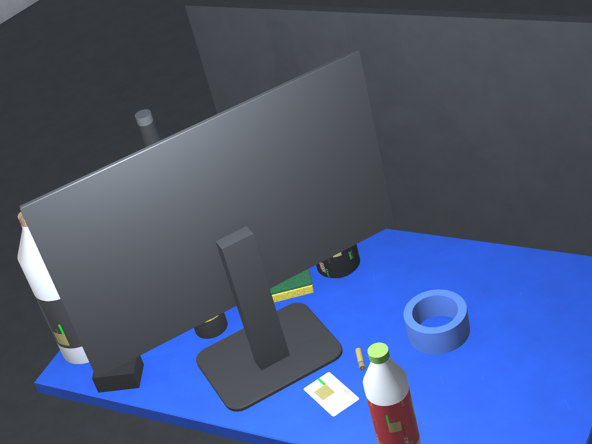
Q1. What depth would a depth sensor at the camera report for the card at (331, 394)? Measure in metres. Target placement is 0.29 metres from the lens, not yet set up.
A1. 1.88

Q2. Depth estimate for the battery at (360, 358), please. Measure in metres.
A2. 1.92

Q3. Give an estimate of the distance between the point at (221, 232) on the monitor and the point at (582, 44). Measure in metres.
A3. 0.73

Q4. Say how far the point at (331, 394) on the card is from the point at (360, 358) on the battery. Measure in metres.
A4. 0.08

